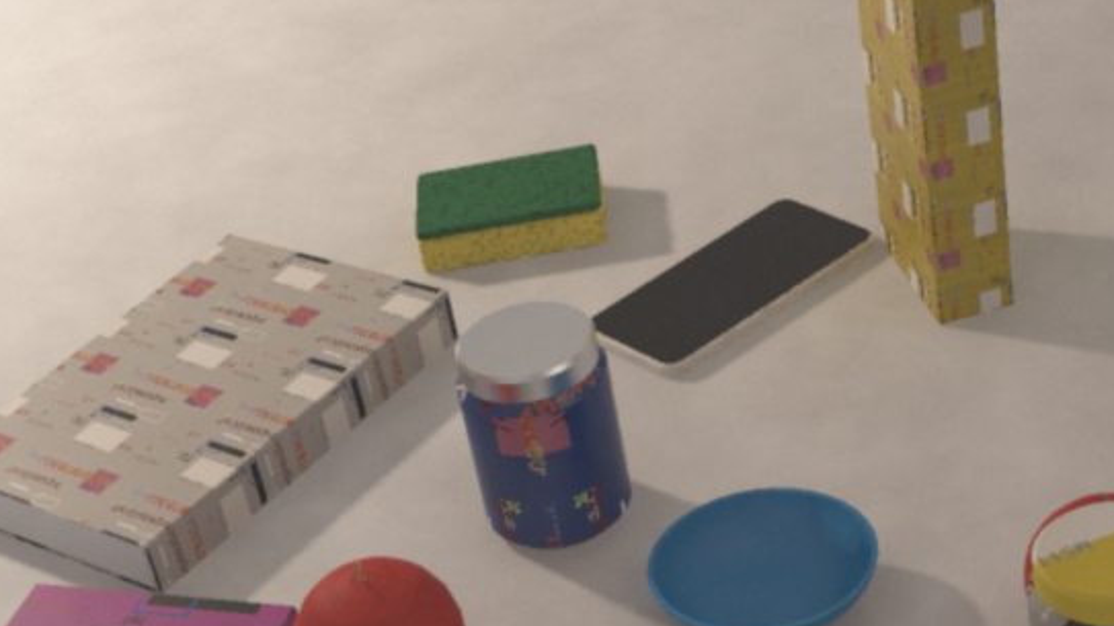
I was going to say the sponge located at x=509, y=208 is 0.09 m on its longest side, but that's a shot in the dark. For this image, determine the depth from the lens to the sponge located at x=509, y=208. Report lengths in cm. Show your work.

True size ≈ 10.7 cm
Opposite edges: (418, 224), (602, 192)
Size in the image = √((602 - 418)² + (224 - 192)²) = 187 px
Focal length ≈ 2460 px
Distance = focal length · true size / size in the image = 2460 · 10.7 / 187 = 140.8 cm
